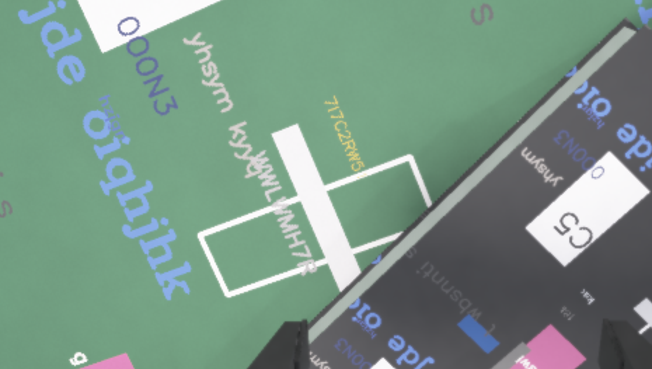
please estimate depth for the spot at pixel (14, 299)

27.4 cm

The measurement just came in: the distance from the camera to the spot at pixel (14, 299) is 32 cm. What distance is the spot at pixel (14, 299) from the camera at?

32 cm

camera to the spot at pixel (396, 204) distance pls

27.5 cm

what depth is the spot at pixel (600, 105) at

21.1 cm

